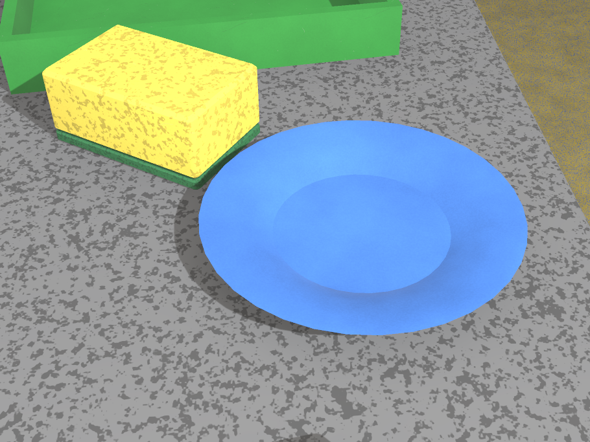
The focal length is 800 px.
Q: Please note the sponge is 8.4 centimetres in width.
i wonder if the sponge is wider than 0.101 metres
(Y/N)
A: N
